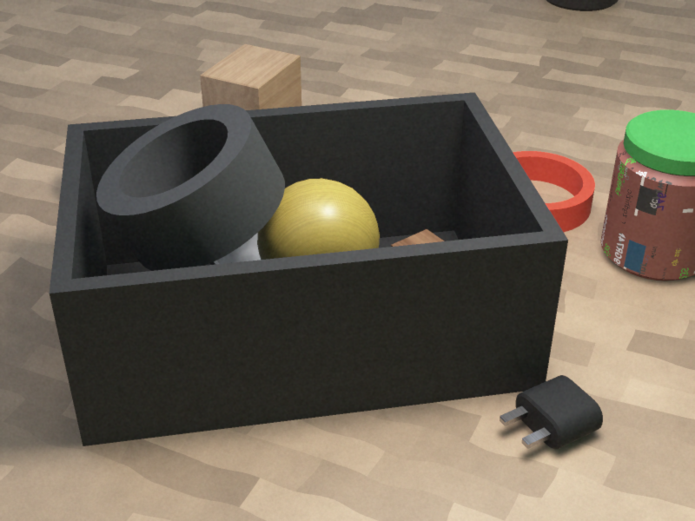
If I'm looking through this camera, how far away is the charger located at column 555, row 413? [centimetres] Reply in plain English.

Depth: 60.5cm.

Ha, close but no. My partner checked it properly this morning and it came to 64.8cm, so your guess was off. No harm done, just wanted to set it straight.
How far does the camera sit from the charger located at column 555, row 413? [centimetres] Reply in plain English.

From what you told me, 64.8cm.

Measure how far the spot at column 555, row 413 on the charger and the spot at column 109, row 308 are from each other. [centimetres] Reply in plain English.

It comes to 29.3cm.

